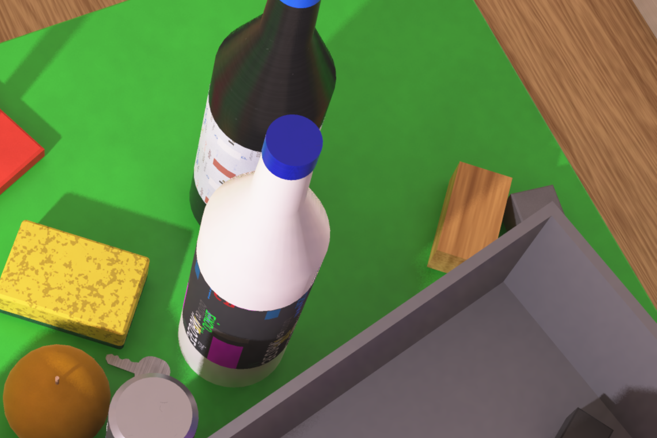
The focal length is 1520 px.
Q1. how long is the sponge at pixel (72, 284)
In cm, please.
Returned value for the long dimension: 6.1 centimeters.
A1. 6.1

